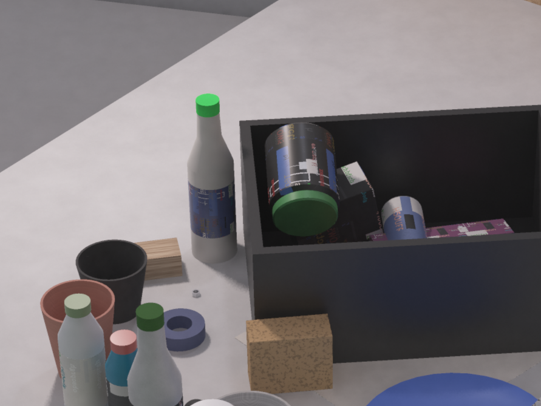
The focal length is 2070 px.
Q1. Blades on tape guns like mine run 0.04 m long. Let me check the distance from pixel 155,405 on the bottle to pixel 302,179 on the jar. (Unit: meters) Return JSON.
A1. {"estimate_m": 0.4}

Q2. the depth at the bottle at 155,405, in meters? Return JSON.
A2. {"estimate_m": 2.26}

